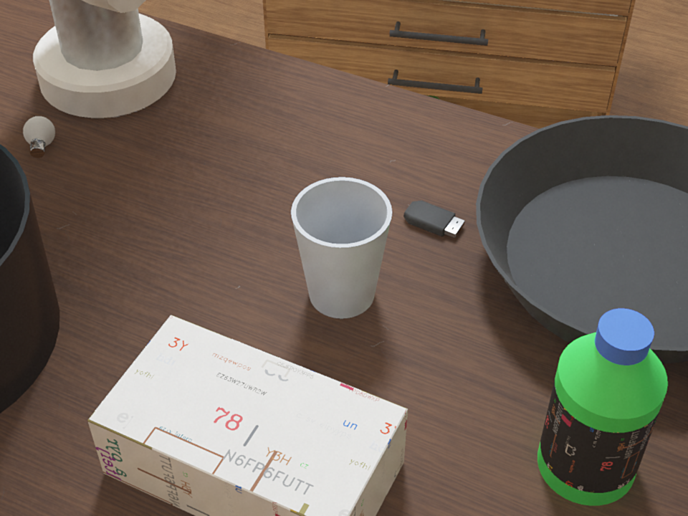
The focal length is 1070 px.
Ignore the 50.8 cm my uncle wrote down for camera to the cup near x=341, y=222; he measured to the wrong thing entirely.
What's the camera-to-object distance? 76.6 cm.
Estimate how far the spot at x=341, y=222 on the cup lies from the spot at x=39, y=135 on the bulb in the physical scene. 28.2 cm.
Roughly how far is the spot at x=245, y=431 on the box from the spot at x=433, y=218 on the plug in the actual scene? 26.8 cm.
